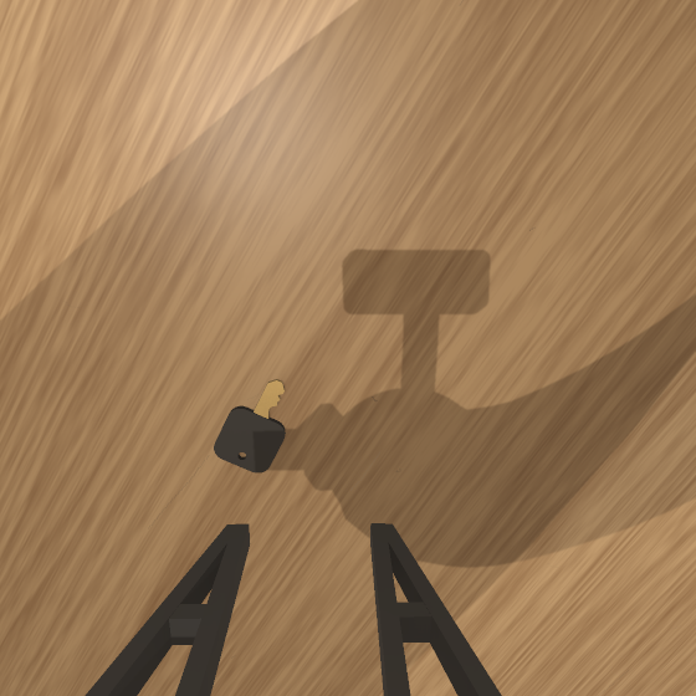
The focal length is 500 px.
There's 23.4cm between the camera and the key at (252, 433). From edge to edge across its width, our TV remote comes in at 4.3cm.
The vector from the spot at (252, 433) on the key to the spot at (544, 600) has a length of 18.4cm.
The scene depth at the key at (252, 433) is 23.4cm.
